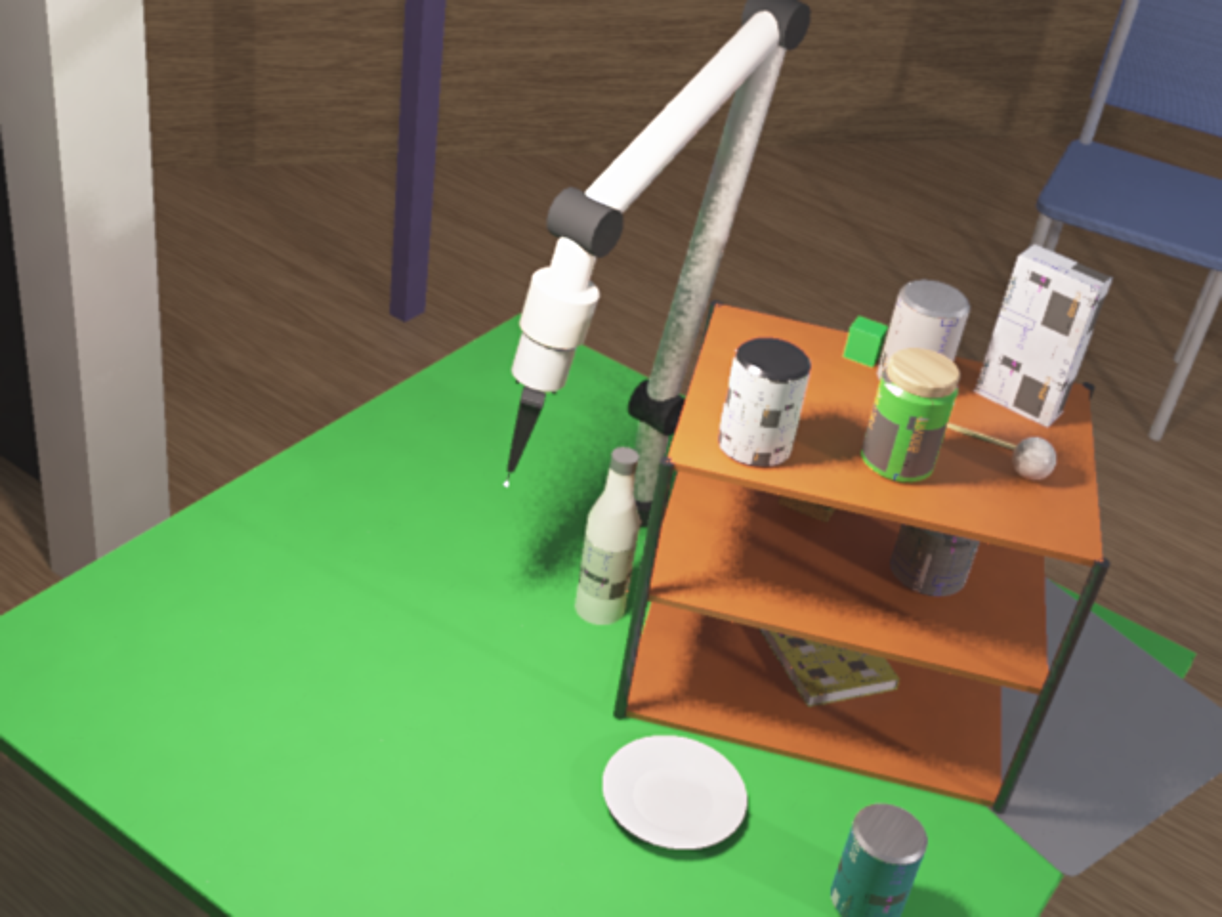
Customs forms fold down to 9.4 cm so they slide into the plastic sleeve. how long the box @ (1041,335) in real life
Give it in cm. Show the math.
Depth ≈ 161.3 cm
Edges: (1012, 410), (1068, 261)
Size in pixels = √((1068 − 1012)² + (410 − 261)²) = 159 px
Focal length ≈ 1540 px
True size = depth × size in pixels ÷ focal length = 161.3 × 159 ÷ 1540 = 16.7 cm
